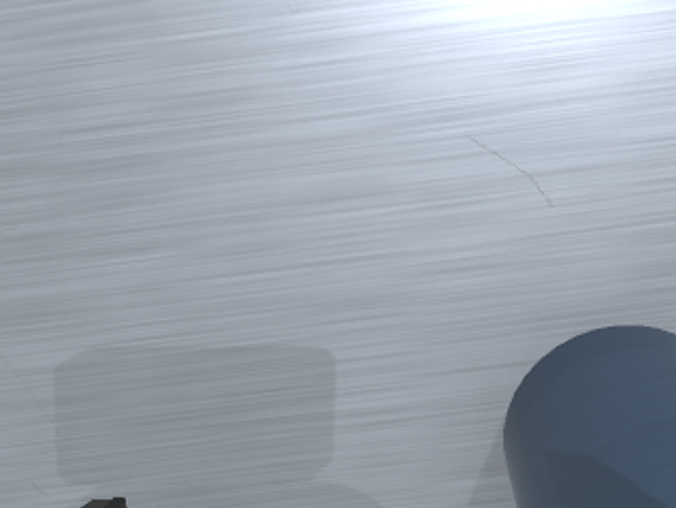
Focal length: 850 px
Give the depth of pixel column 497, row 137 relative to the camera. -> 24.2 cm.
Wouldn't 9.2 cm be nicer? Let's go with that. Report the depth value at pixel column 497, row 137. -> 24.2 cm.
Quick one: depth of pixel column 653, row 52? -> 23.2 cm.
